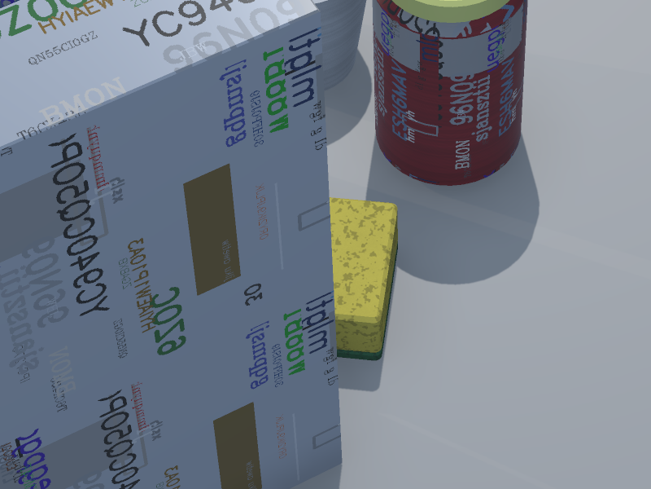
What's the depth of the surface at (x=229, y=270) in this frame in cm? 100.3 centimeters
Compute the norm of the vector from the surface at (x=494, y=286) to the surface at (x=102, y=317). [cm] 29.7 centimeters
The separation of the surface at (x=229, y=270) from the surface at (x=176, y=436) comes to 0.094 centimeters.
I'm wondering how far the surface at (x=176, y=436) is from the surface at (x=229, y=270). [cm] 0.094 centimeters can't be right. It looks like about 10.6 centimeters.
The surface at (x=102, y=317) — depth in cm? 98.2 centimeters
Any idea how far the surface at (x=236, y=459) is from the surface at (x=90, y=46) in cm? 27.5 centimeters
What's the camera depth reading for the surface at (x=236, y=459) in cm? 111.5 centimeters
